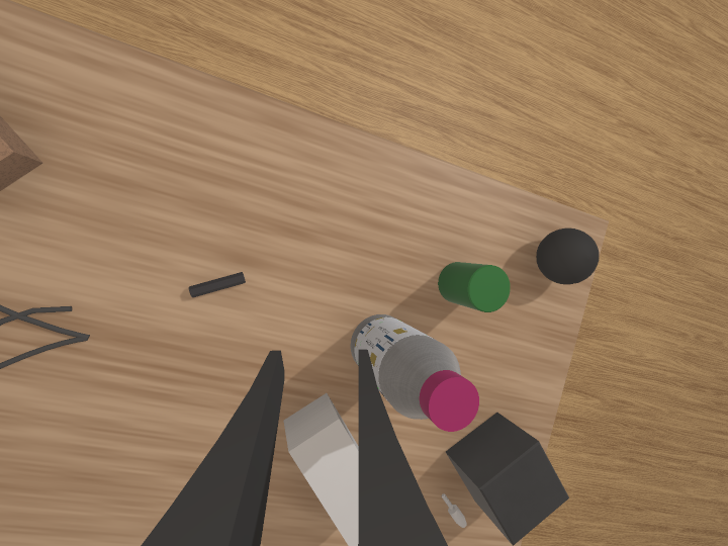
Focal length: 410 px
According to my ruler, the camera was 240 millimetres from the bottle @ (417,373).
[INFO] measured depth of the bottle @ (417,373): 240 millimetres
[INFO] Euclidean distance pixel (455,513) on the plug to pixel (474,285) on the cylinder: 217 millimetres
